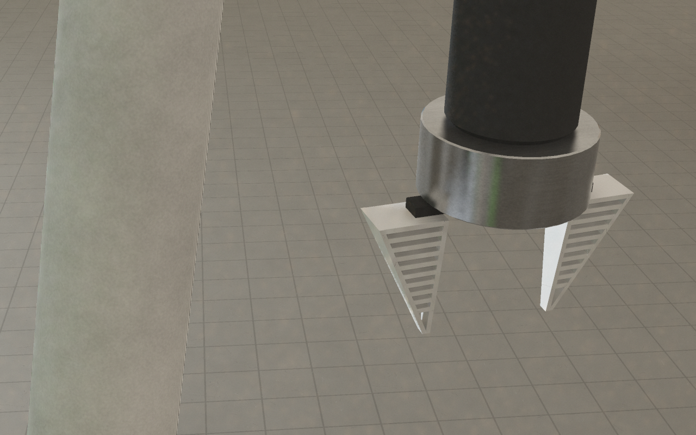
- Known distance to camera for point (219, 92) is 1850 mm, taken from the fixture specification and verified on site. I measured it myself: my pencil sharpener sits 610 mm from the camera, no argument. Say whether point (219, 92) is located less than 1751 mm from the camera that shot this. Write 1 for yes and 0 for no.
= 0
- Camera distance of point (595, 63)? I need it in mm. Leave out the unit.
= 2111
